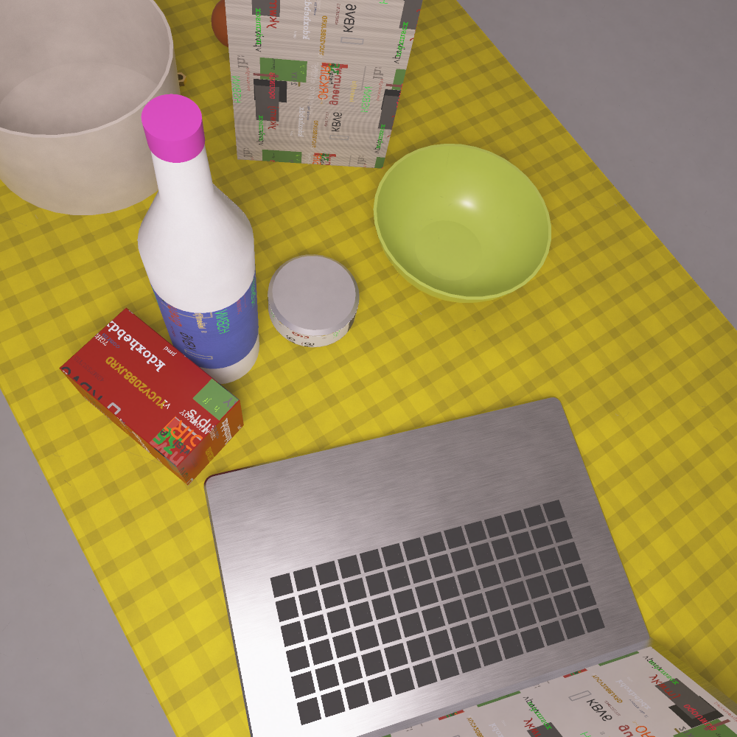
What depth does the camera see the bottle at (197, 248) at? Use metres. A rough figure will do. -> Roughly 0.41 m.
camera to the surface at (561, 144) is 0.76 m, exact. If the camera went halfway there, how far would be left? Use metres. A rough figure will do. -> 0.38 m.
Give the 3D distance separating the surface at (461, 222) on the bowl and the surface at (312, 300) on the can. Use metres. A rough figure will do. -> Roughly 0.2 m.
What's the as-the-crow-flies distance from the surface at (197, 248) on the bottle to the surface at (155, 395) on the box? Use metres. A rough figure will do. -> Roughly 0.16 m.
